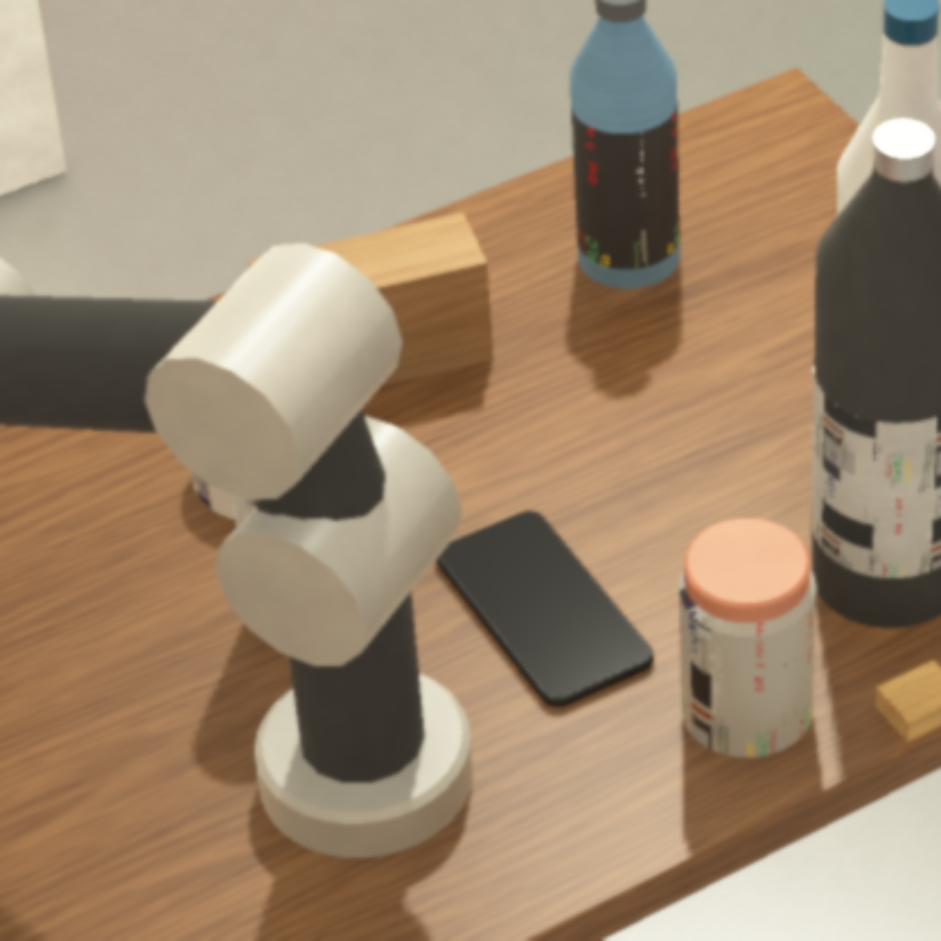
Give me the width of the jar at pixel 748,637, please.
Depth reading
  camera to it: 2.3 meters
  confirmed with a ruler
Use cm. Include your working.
Distance from the camera = 230.0 cm (from the question)
Edge pixels: (680, 638), (813, 638)
Size in pixels = 813 - 680 = 133 px
Focal length: about 3530 px
Physical size = distance from the camera * size in pixels / focal length = 230.0 * 133 / 3530 = 8.7 cm
